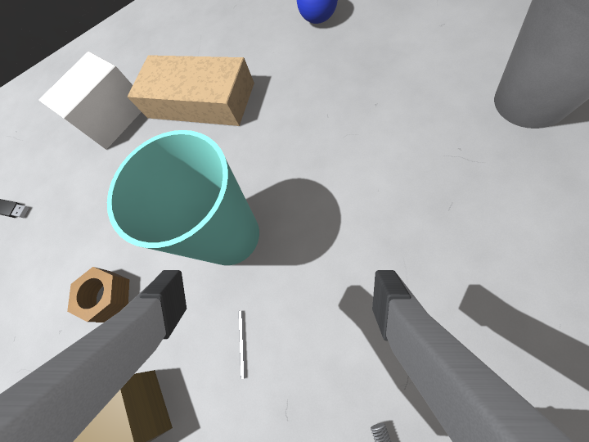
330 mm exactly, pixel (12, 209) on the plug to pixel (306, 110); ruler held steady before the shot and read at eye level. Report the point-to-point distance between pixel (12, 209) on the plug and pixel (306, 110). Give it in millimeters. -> 330 mm
